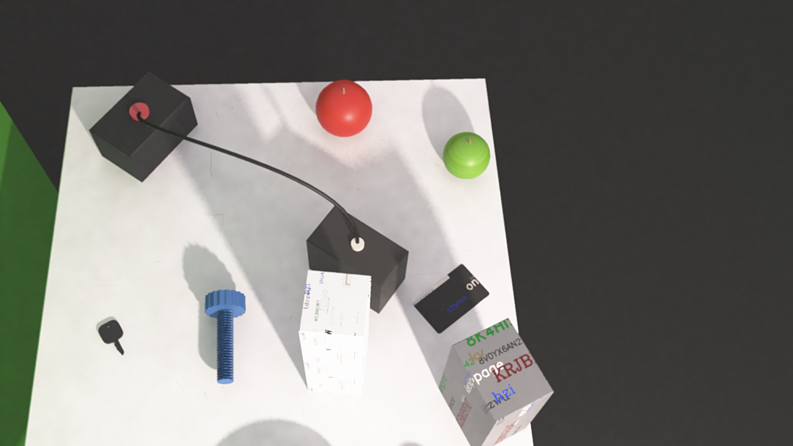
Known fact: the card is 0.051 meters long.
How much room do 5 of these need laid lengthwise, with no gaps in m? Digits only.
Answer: 0.255
